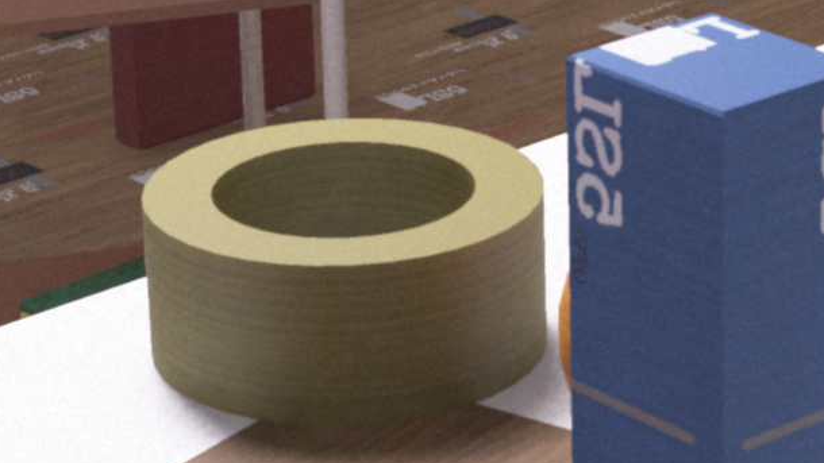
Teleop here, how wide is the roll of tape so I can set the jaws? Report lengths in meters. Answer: 0.113 m
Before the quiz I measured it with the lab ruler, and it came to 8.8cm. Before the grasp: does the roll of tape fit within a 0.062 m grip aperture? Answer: no
